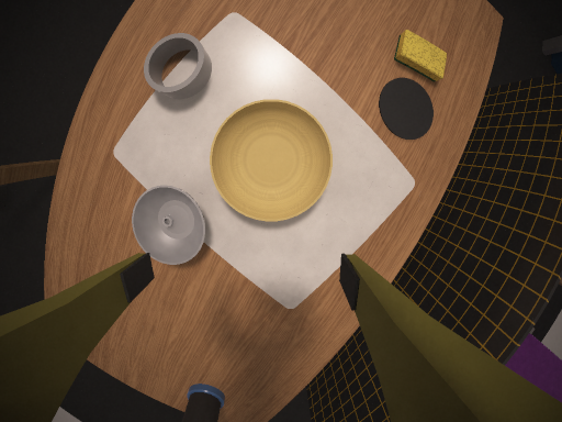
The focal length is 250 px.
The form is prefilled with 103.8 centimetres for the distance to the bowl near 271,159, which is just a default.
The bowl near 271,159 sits 36 centimetres from the camera.
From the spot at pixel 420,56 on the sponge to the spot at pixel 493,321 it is 50.3 centimetres.
